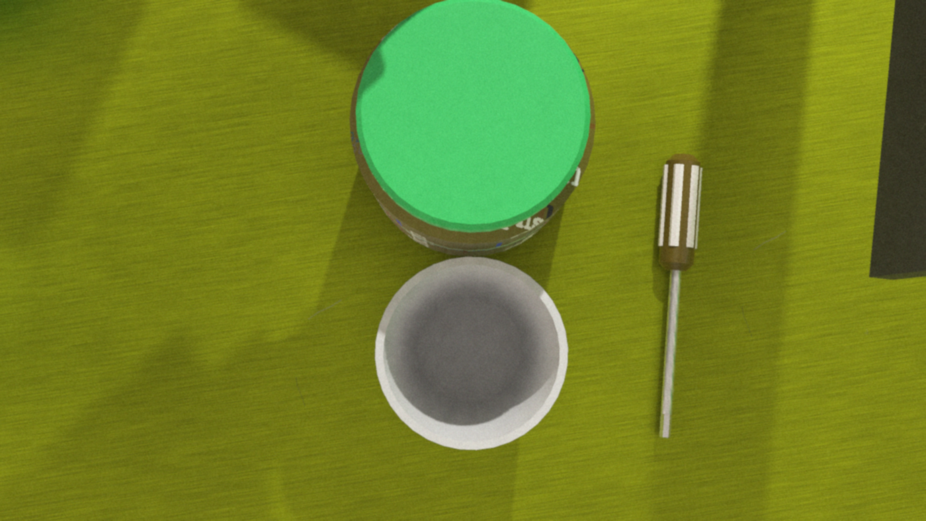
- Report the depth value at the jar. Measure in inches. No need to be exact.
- approx. 19 inches
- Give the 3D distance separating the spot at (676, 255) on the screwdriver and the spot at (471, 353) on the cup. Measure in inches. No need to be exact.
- approx. 4 inches
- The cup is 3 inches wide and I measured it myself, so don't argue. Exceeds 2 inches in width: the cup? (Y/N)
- Y
